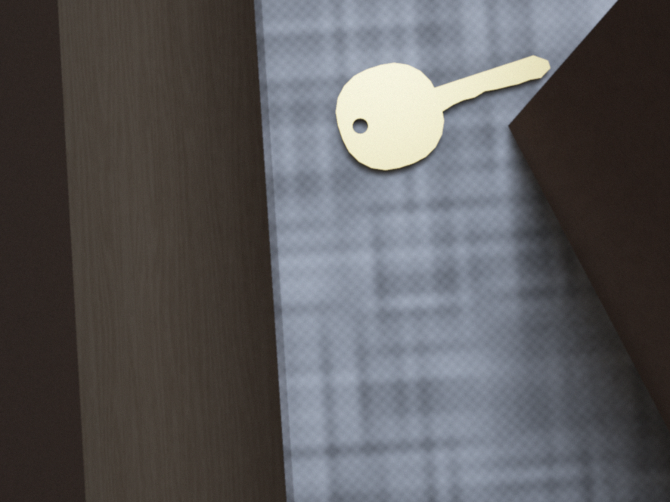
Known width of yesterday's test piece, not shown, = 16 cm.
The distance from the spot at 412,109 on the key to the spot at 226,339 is 75 cm.
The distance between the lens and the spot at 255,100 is 107 cm.
